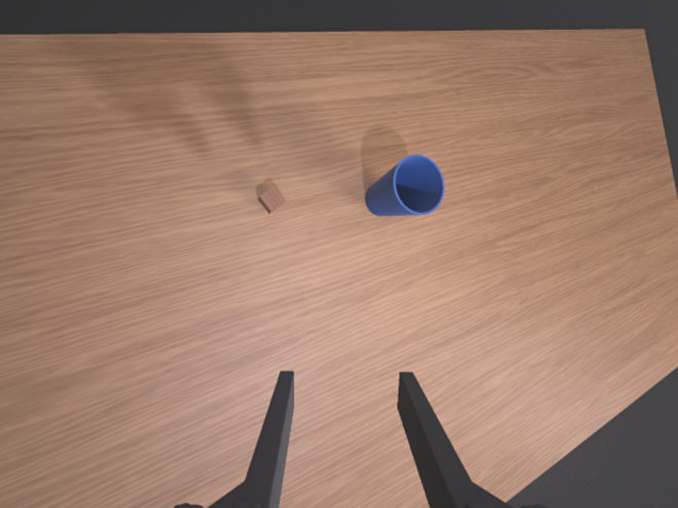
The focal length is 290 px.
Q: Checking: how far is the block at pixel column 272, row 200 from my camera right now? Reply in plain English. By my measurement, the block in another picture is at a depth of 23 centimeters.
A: The z-distance from the camera to the block at pixel column 272, row 200 is 38.4 centimeters.
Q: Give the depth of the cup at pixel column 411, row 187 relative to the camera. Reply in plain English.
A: In camera coordinates, the cup at pixel column 411, row 187 has a depth of 44.1 centimeters.
